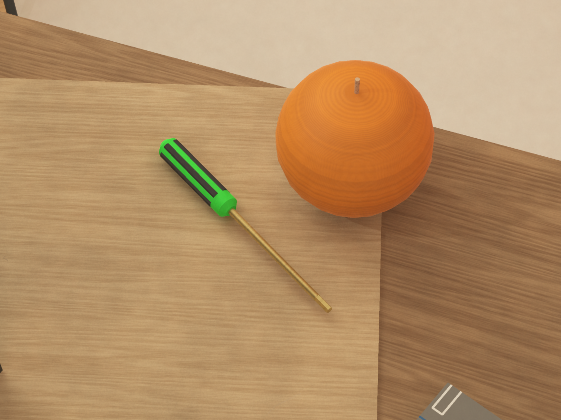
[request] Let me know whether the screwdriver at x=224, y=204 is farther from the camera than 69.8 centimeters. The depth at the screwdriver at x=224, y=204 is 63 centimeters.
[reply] no
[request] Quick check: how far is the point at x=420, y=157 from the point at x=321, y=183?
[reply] 4.6 centimeters
